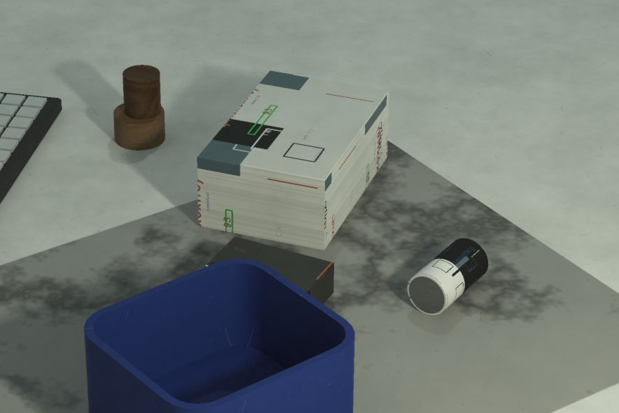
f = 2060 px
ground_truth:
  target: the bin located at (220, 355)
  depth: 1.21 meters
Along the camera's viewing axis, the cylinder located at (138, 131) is 1.42 meters out.
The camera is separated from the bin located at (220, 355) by 1.21 meters.
